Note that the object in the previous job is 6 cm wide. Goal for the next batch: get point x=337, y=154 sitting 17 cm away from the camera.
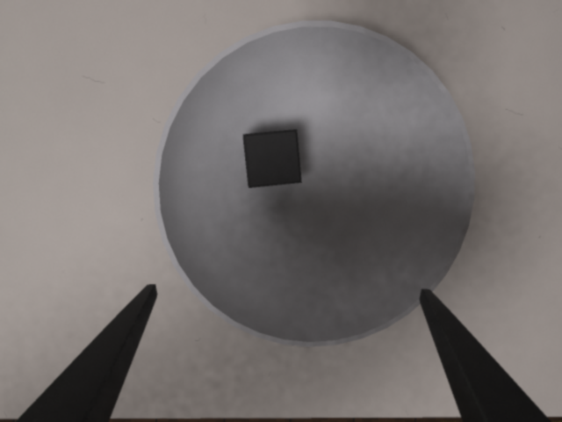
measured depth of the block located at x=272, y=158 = 23 cm
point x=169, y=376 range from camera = 27 cm
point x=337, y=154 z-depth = 26 cm
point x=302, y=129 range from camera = 26 cm
